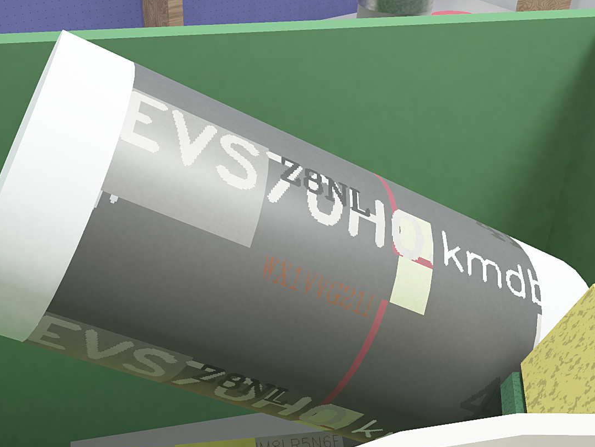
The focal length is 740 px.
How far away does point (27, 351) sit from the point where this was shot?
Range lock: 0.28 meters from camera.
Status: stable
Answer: 0.28 meters
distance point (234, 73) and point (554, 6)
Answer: 3.185 meters
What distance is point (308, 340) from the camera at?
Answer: 0.148 meters
